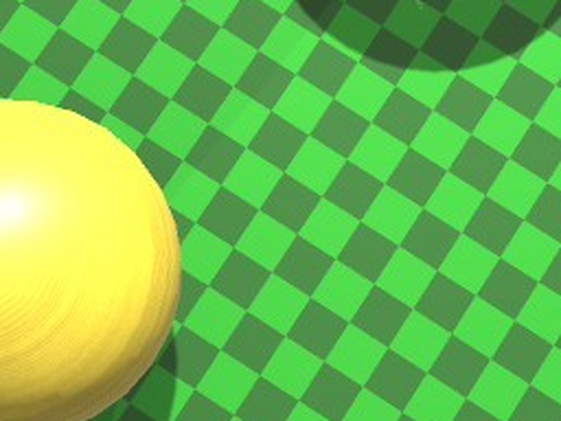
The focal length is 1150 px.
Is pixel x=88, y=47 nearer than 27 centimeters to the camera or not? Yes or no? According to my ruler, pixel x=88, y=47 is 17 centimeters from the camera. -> Yes
